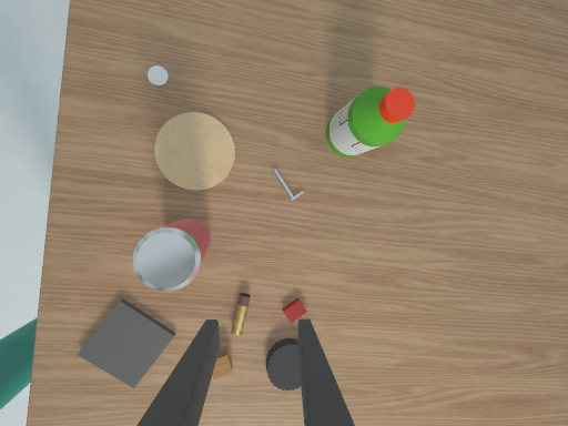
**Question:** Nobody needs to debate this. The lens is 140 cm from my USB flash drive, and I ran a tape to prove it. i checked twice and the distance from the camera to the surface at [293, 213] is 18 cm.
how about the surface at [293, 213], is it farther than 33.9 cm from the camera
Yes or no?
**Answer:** no

